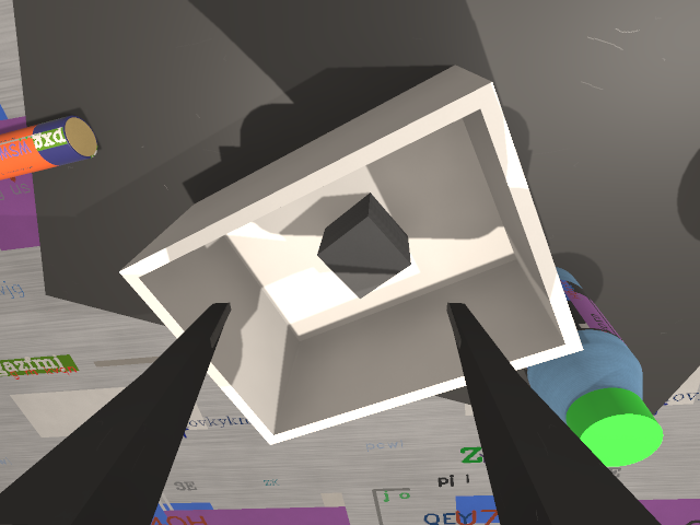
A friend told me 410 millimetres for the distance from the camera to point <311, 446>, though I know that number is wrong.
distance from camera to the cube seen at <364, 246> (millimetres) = 197
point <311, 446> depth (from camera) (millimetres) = 326
